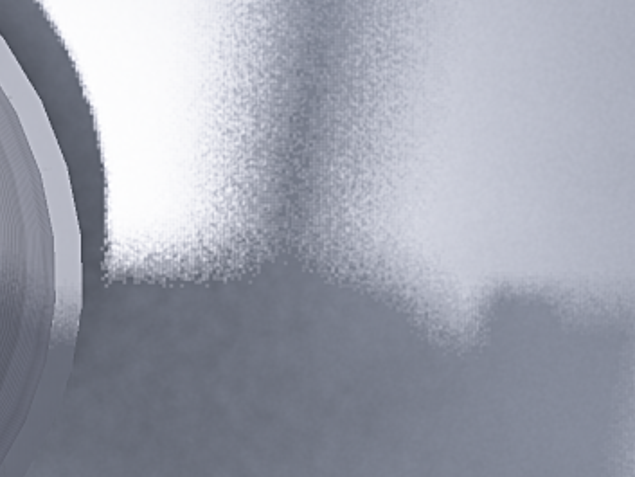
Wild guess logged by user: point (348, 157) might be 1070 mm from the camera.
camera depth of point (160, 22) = 165 mm.
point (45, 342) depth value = 146 mm.
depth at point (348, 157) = 172 mm.
